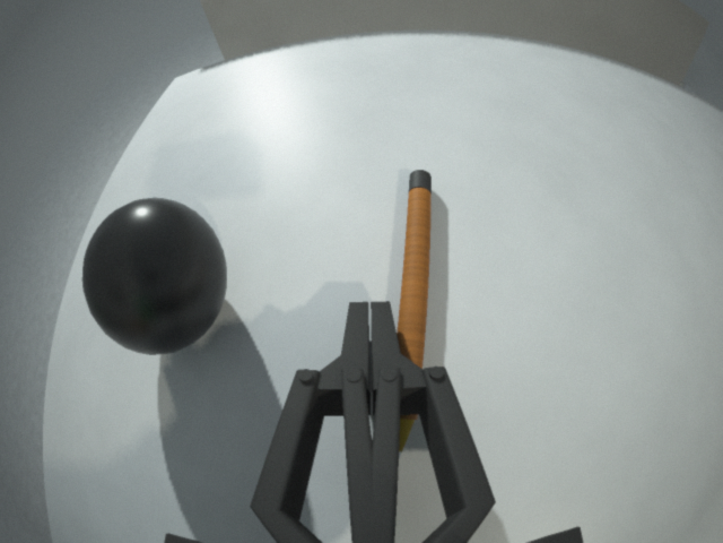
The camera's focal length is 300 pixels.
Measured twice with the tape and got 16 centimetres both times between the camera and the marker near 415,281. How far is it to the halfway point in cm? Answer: That comes to 8 centimetres.
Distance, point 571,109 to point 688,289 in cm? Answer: I get 21.4 centimetres.
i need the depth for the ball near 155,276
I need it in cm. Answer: 11.1 centimetres.
